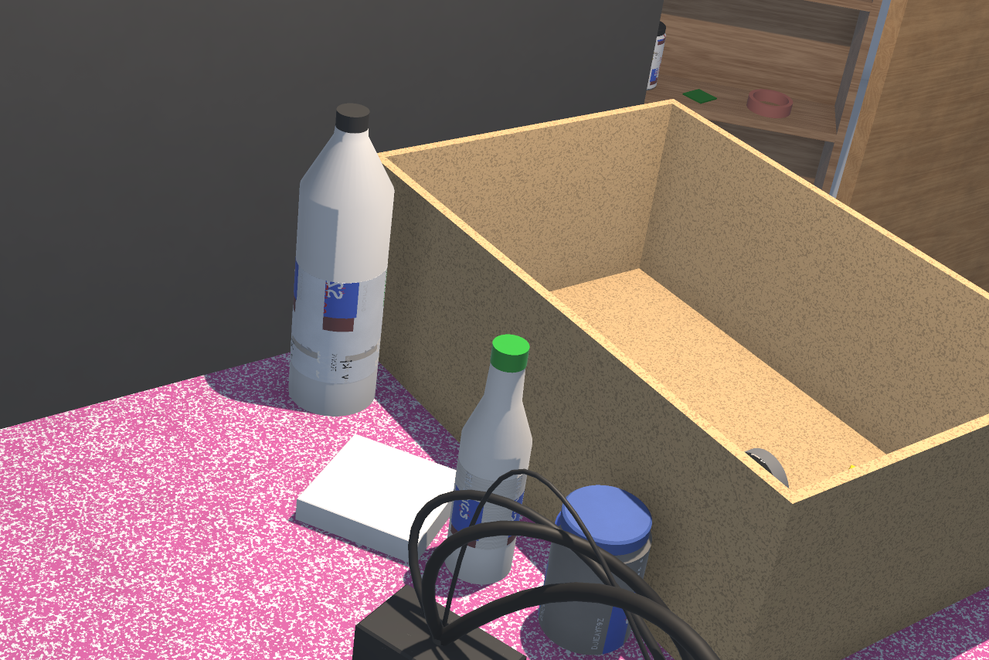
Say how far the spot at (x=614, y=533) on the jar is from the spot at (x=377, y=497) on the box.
Around 255 millimetres, point to point.
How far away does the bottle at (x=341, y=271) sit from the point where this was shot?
Around 1355 millimetres.
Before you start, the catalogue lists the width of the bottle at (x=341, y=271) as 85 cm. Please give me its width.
It looks closer to 85 millimetres, so I'd double-check that 85 cm.
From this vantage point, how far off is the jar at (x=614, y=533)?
1151 millimetres or so.
